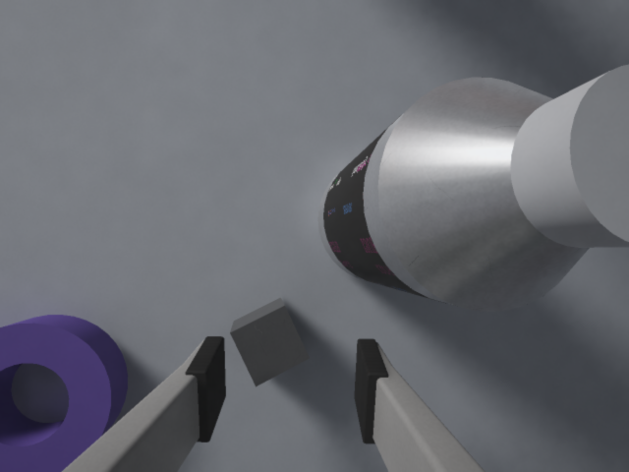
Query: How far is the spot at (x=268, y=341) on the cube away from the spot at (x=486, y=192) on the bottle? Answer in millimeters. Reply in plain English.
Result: Measured in 3D, the distance from the spot at (x=268, y=341) on the cube to the spot at (x=486, y=192) on the bottle is 107 mm.
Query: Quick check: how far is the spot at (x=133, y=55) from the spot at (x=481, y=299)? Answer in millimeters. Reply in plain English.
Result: The 3D distance between the spot at (x=133, y=55) and the spot at (x=481, y=299) comes to 182 mm.
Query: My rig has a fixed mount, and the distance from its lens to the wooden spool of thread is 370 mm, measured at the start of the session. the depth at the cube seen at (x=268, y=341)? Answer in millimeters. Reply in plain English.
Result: The camera sees the cube seen at (x=268, y=341) at a depth of 148 mm.
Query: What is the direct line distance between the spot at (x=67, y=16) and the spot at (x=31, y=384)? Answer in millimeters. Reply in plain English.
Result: Straight-line distance, the spot at (x=67, y=16) to the spot at (x=31, y=384): 168 mm.
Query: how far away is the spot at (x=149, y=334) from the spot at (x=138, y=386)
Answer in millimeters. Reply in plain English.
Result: The vector from the spot at (x=138, y=386) to the spot at (x=149, y=334) has a length of 24 mm.
